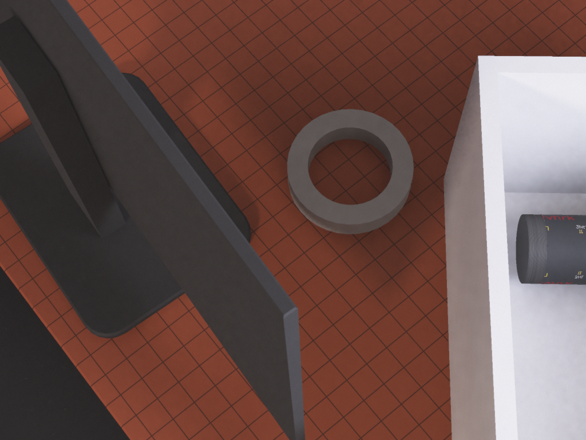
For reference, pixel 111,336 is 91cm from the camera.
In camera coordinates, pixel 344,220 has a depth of 93cm.
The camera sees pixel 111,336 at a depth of 91cm.
